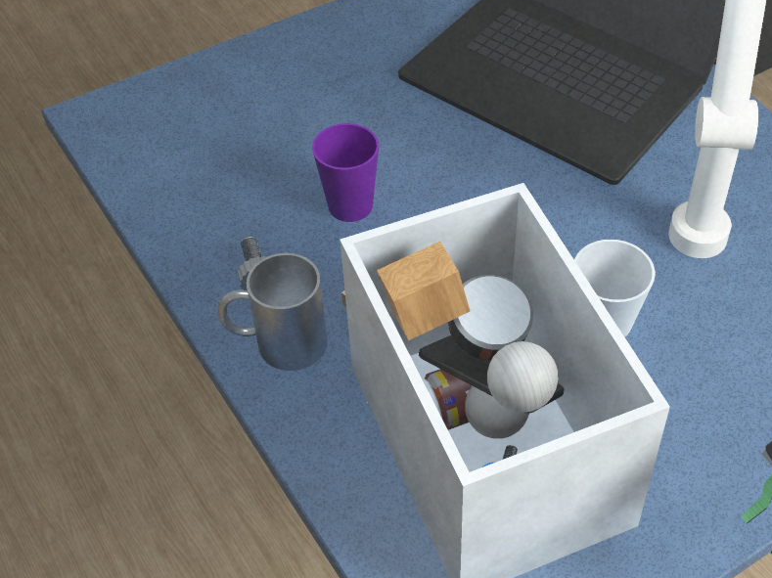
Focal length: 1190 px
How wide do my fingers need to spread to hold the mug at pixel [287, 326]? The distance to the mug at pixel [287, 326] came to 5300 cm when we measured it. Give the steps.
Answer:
5300 cm can't be right, so I'll go by the picture.
Depth ≈ 130.7 cm
Edges: (249, 275), (324, 350)
Apparent size = √((324 − 249)² + (350 − 275)²) = 106 px
True size = depth × apparent size / focal length = 130.7 × 106 / 1190 = 11.6 cm
